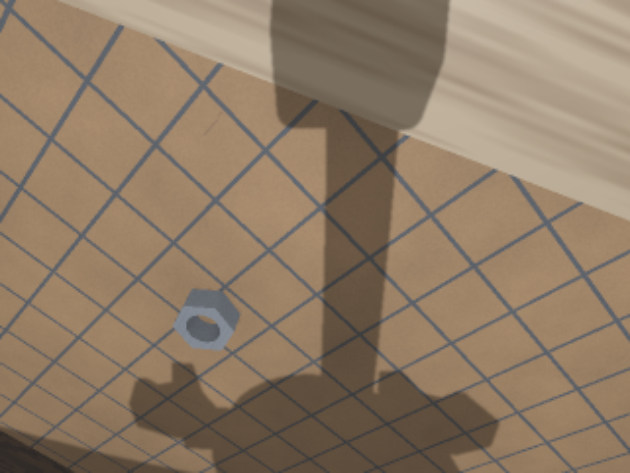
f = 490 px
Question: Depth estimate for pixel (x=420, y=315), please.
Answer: Roughly 16.6 cm.

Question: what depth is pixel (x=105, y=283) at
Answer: Roughly 17.4 cm.

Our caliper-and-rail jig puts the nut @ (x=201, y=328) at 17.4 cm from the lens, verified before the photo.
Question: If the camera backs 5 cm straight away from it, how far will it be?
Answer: 22.4 cm.

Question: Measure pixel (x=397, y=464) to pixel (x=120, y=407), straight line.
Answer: Roughly 12.9 cm.

